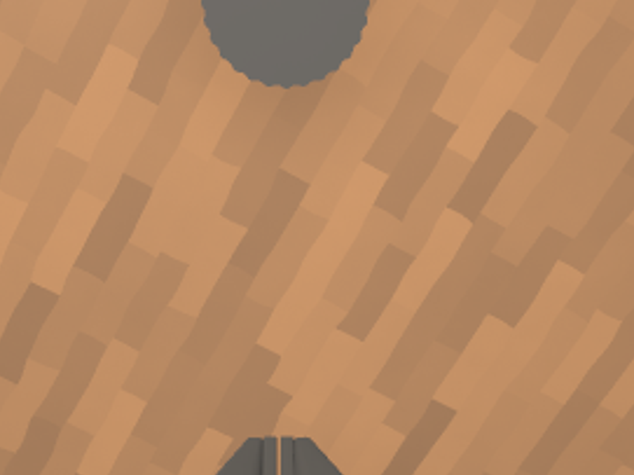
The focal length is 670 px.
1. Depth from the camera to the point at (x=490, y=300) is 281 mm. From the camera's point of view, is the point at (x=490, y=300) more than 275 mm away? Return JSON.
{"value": true}
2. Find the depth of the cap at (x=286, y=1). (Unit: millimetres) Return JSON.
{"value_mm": 221}
